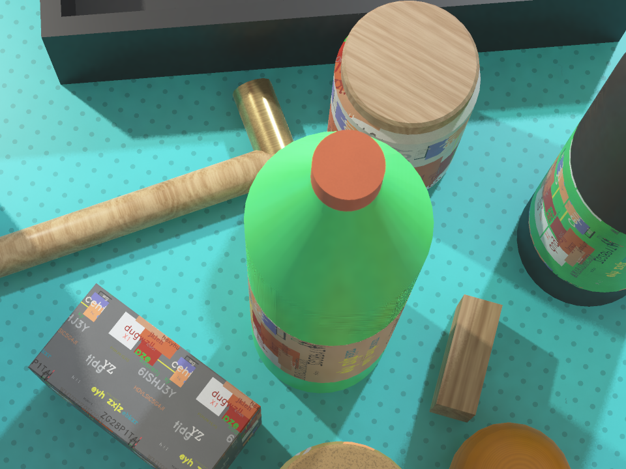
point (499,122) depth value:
86 centimetres.
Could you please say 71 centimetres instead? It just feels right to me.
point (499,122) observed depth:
86 centimetres.
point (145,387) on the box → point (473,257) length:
24 centimetres.
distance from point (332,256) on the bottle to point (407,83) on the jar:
20 centimetres.
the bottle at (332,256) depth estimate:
55 centimetres.
